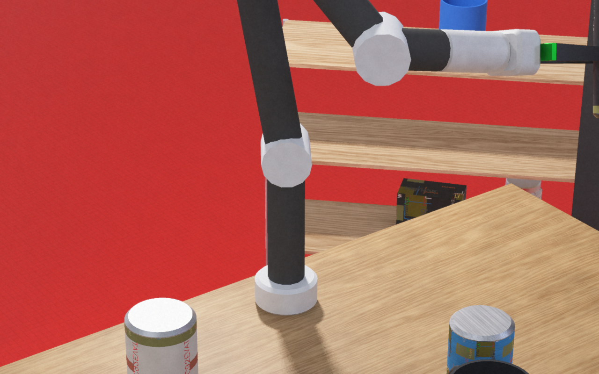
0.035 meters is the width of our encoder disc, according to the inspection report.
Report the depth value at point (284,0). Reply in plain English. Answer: About 5.3 meters from the camera.
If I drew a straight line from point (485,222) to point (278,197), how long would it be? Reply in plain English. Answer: roughly 0.4 meters
